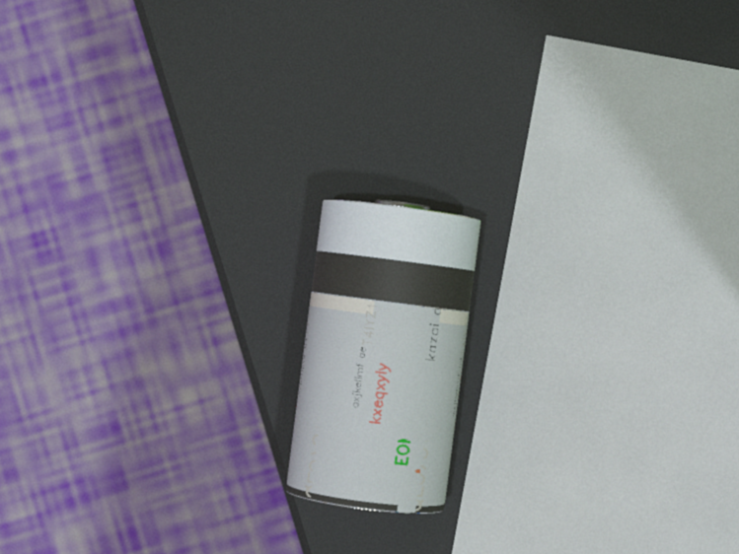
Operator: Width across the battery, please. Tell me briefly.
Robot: Around 1.3 inches across.
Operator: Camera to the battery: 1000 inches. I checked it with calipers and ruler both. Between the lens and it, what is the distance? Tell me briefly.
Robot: I think there's been a mix-up: it looks like 15.3 inches, not 1000 inches.
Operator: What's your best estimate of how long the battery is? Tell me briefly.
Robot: I make the battery about 2.4 inches.
